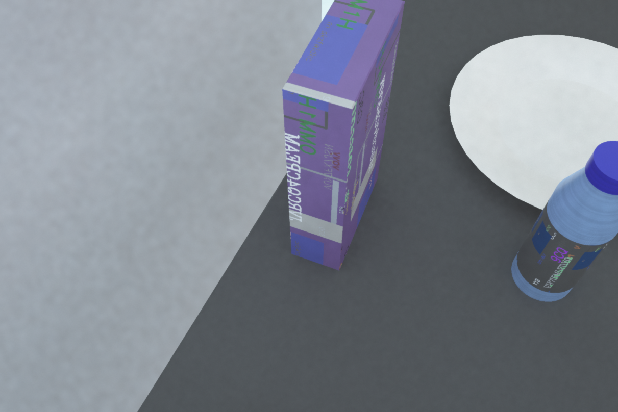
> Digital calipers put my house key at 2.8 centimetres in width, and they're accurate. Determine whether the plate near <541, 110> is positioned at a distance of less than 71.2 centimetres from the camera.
yes
